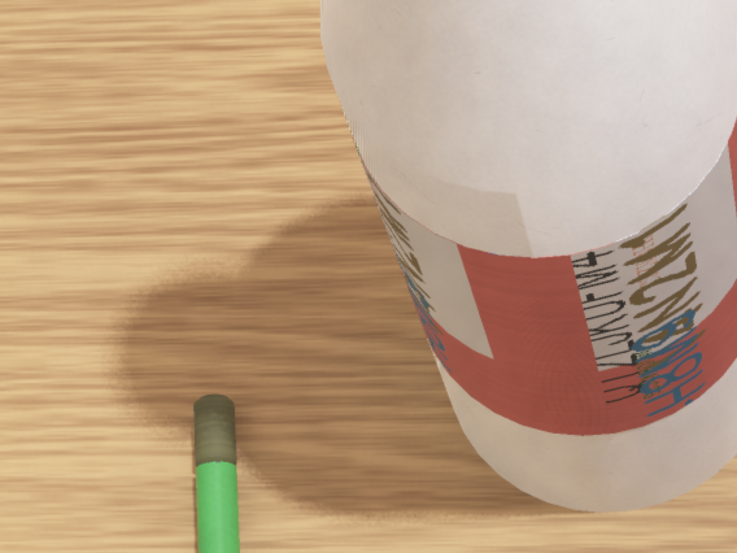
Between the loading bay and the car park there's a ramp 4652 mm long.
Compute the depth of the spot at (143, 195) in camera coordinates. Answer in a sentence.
Its depth is about 598 mm.
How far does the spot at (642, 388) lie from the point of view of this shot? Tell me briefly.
506 mm.
